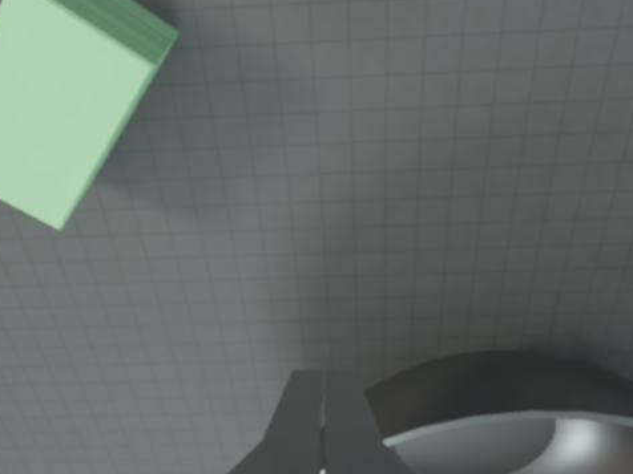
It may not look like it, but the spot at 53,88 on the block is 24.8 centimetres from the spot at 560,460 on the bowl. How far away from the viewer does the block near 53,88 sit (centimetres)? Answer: about 15.2 centimeters
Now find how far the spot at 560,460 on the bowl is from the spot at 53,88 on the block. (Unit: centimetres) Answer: 24.8 centimeters
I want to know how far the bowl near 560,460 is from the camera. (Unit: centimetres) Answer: about 26.9 centimeters
